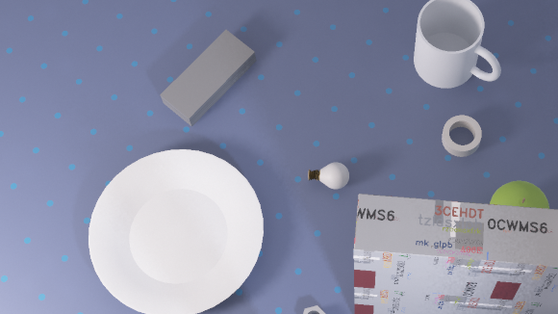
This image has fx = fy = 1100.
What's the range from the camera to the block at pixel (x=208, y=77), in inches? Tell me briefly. The block at pixel (x=208, y=77) sits about 53.4 inches away.
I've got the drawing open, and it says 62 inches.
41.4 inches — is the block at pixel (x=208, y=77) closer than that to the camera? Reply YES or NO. NO
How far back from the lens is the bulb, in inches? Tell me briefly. Depth: 59.5 inches.
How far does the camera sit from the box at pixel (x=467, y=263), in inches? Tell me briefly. The depth is 46.2 inches.
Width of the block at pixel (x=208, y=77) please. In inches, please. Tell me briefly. 2.5 inches wide.
